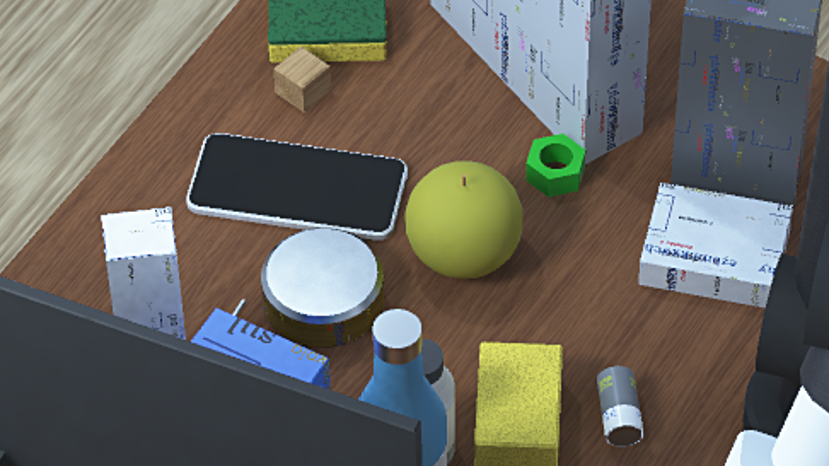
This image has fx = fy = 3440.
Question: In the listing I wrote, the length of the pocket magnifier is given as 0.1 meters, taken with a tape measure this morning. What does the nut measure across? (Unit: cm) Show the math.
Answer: Distance from the camera ≈ 246.2 cm
Endpoints: (527, 165), (584, 165)
Size in pixels = 584 − 527 = 57 px
Physical size = distance from the camera × size in pixels ÷ focal length = 246.2 × 57 ÷ 3440 = 4.1 cm
